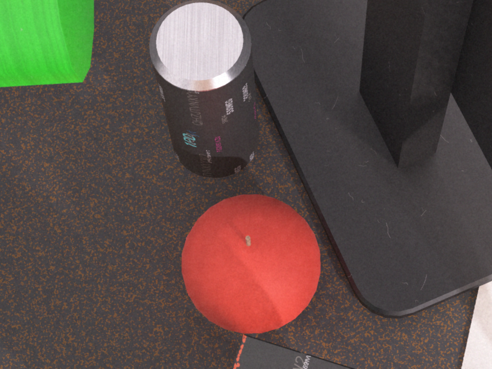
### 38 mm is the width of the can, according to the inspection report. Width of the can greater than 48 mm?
no

